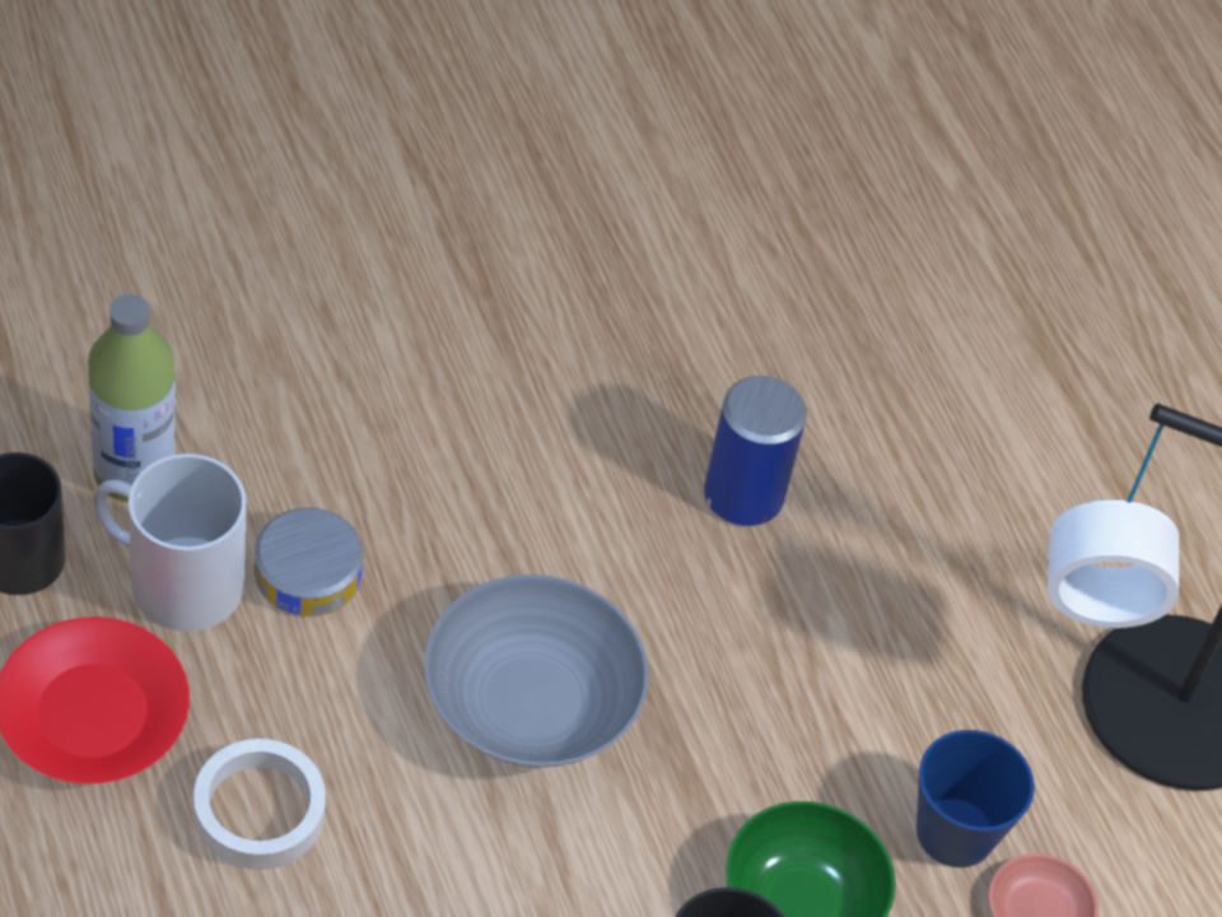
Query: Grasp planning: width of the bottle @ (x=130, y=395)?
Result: 6 cm
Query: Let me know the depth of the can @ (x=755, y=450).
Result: 242 cm
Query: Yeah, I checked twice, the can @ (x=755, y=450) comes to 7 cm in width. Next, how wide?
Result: 7 cm
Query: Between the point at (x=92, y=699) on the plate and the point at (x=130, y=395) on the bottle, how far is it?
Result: 25 cm
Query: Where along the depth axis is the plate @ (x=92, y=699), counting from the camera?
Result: 259 cm
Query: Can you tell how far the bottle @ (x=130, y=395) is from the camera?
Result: 258 cm
